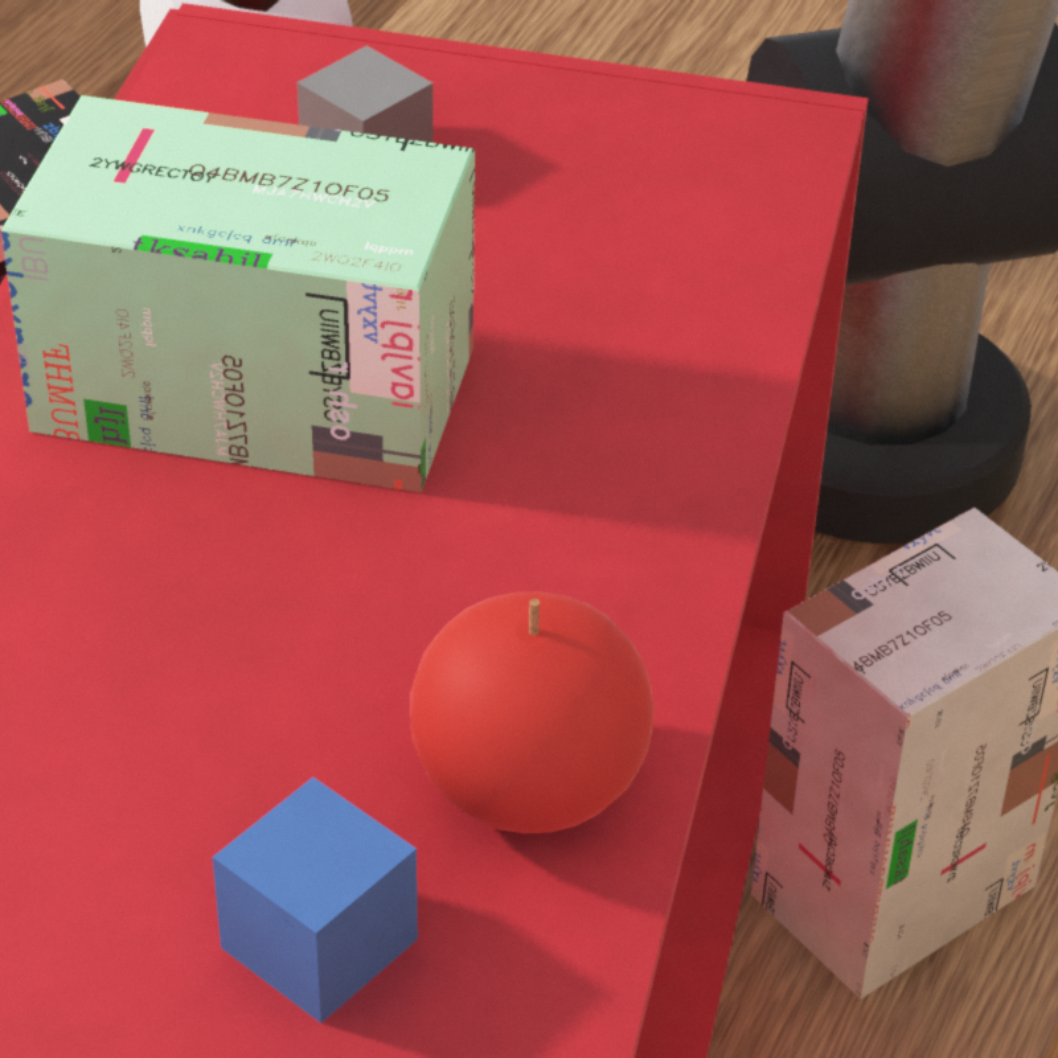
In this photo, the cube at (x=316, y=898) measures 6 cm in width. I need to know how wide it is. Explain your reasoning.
Real size = 6.0 cm, as given
Answer: 6.0 cm
